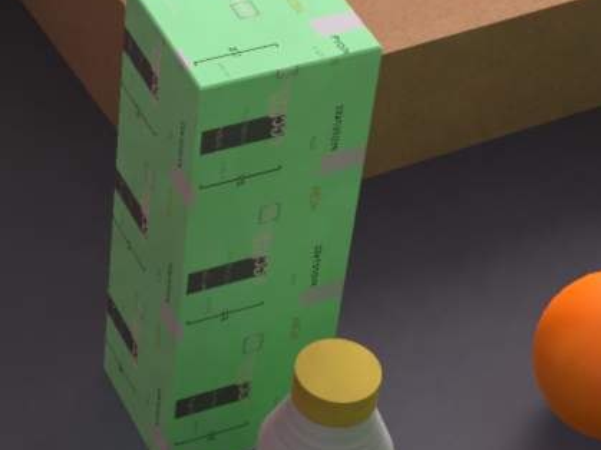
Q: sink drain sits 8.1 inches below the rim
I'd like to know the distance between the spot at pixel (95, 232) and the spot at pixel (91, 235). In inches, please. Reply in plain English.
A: It's about 0.1 inches.
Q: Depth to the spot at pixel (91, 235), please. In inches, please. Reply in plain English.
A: It's 38 inches away.
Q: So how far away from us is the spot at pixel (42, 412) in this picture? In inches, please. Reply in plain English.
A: It's roughly 34.9 inches from the lens.
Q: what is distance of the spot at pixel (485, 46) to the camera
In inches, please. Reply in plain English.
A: The depth is 39.2 inches.
